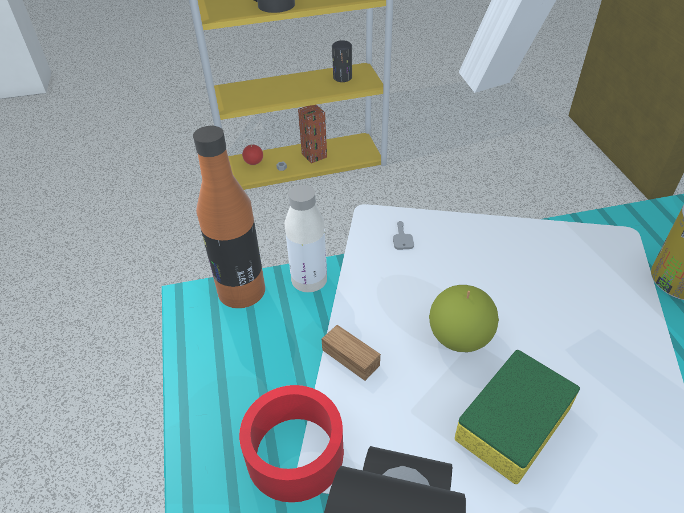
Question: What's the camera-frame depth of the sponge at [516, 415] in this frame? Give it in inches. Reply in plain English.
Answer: Relative to the camera, the sponge at [516, 415] sits at a depth of 22 inches.

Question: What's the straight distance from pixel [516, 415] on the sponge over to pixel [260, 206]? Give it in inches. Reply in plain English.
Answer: Between pixel [516, 415] on the sponge and pixel [260, 206], the distance is 61.5 inches.

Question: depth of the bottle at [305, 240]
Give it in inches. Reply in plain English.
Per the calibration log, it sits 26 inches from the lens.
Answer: The z-distance from the camera to the bottle at [305, 240] is 26 inches.

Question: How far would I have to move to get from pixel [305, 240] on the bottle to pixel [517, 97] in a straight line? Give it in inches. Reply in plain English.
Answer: The direct distance between pixel [305, 240] on the bottle and pixel [517, 97] works out to 81.8 inches.

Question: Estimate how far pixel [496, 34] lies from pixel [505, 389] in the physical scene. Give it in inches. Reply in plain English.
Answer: Straight-line distance, pixel [505, 389] to pixel [496, 34]: 13.2 inches.

